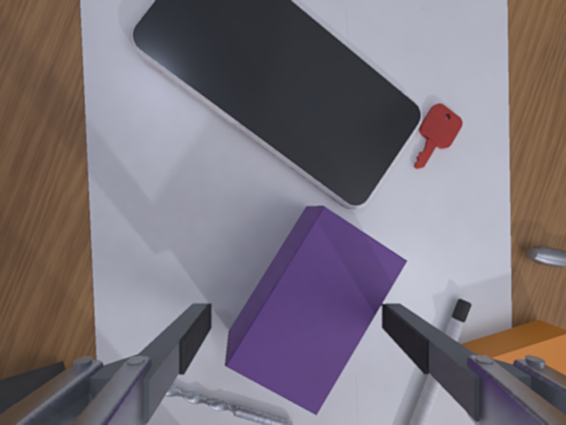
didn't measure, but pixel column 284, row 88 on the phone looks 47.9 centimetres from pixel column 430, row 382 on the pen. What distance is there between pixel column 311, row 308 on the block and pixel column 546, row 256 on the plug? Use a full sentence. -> A straight line from pixel column 311, row 308 on the block to pixel column 546, row 256 on the plug would be 16.5 centimetres long.
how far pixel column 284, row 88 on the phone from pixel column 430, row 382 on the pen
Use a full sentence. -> The segment joining pixel column 284, row 88 on the phone and pixel column 430, row 382 on the pen has a length of 20 centimetres.
